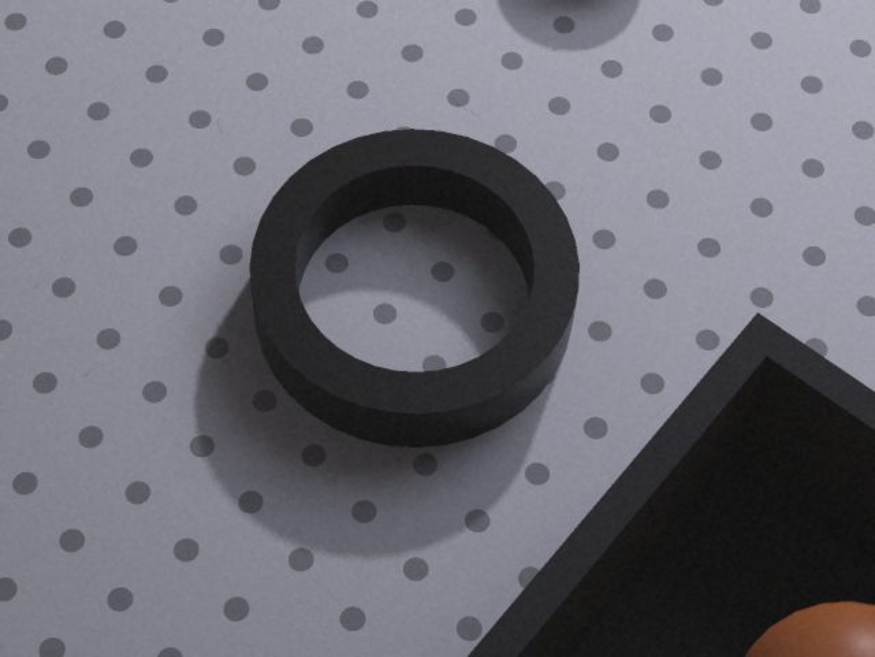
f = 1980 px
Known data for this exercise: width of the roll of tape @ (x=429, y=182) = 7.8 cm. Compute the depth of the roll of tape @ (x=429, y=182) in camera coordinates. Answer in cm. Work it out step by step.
Actual size = 7.8 cm (as stated)
Opposite edges: (252, 288), (577, 288)
Size in the image = 577 - 252 = 325 px
Depth = focal length · actual size / size in the image = 1980 · 7.8 / 325 = 47.5 cm
